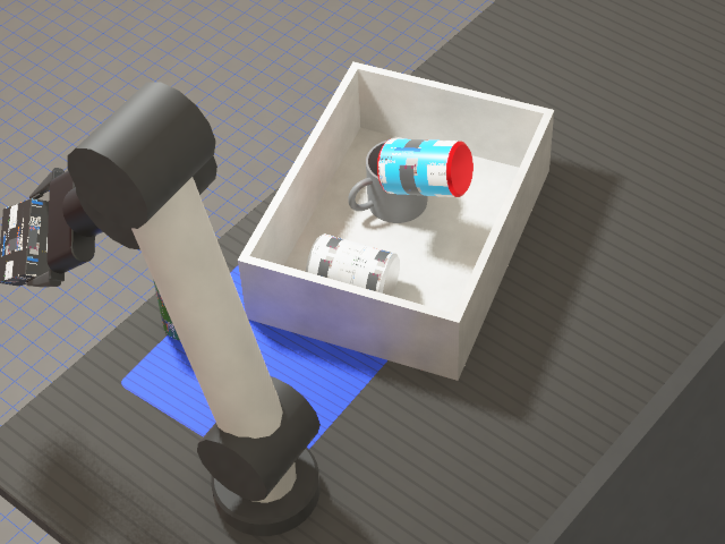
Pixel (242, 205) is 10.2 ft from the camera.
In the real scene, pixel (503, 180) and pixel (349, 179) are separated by 0.7 ft, point to point.
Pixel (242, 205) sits 10.2 ft from the camera.
